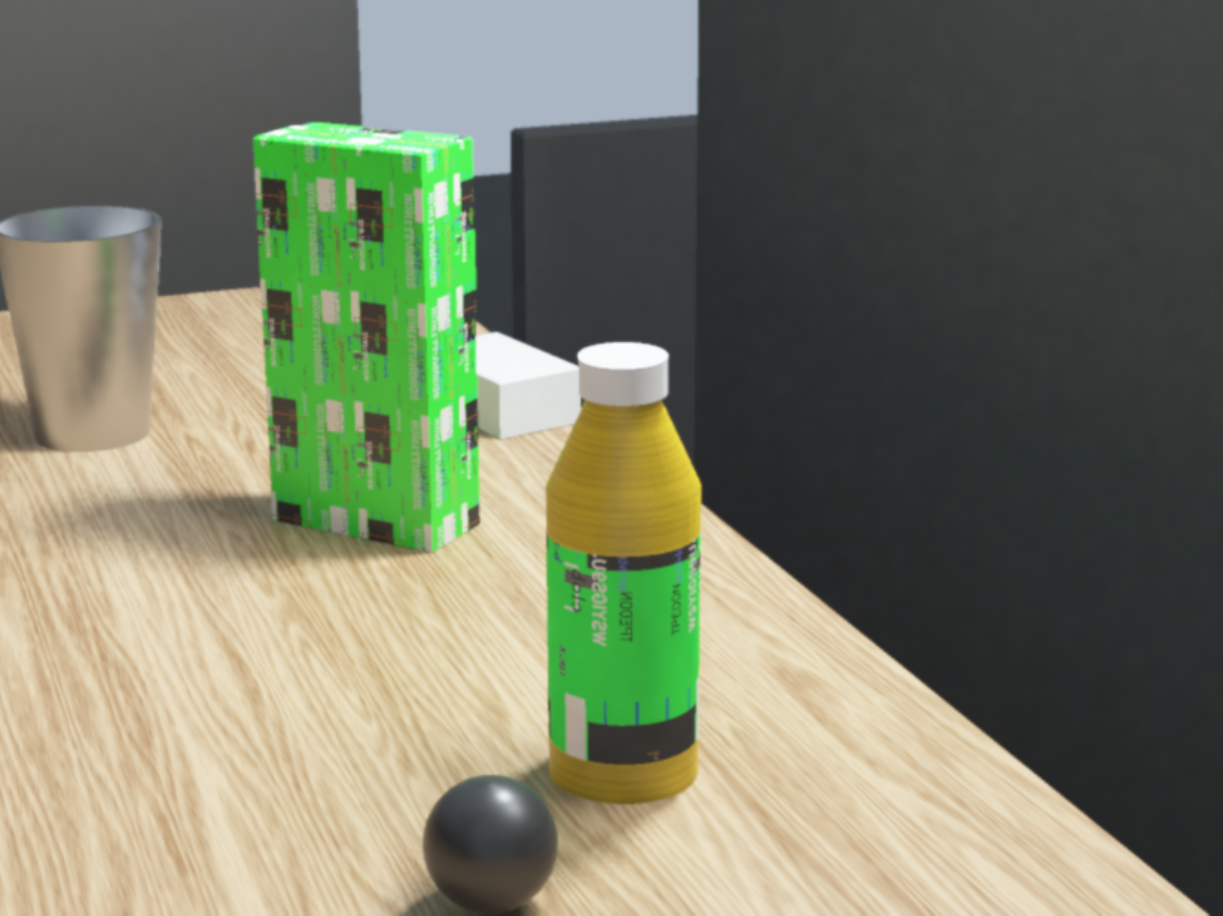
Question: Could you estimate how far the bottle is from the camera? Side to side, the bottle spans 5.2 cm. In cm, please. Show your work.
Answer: Real span = 5.2 cm (as stated)
Opposite edges: (546, 573), (700, 573)
Span in pixels = 700 - 546 = 154 px
Focal length ~ 2220 px
Distance from the camera = focal length * real span / span in pixels = 2220 * 5.2 / 154 = 75.0 cm
